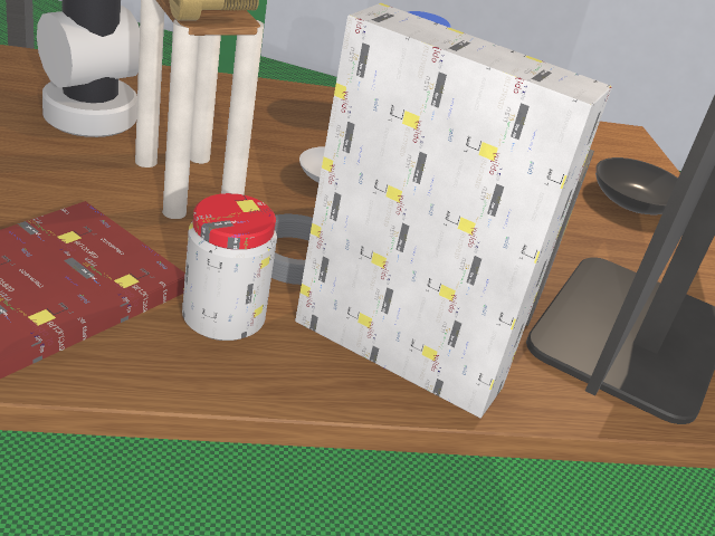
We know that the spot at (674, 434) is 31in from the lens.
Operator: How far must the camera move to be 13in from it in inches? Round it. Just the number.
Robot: 18
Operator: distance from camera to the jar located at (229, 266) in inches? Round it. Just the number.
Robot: 29
